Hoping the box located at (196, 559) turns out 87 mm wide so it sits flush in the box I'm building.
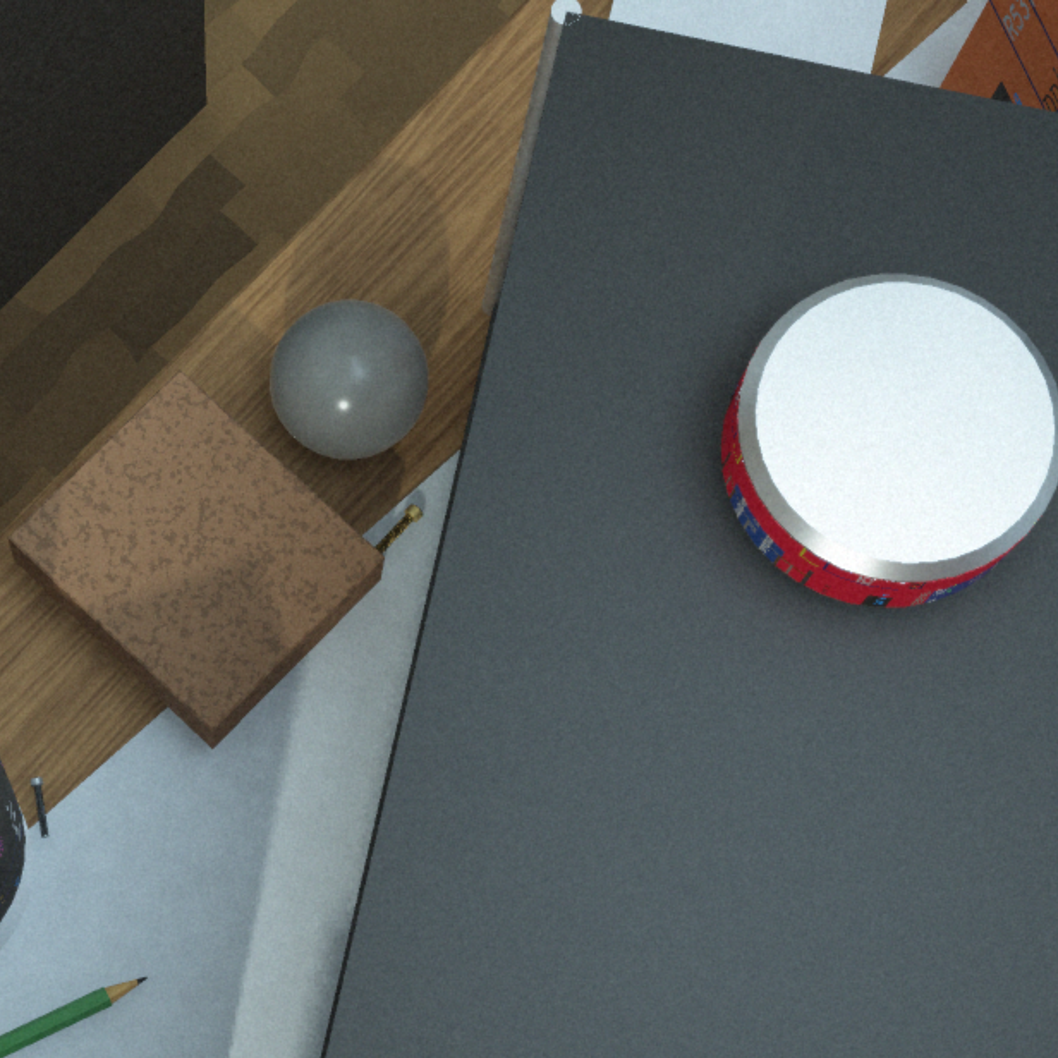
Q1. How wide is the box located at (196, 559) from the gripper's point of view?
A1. approx. 104 mm

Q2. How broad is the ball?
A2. approx. 55 mm

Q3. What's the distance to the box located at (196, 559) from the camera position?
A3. approx. 971 mm

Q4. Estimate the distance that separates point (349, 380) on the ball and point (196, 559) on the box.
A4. approx. 82 mm

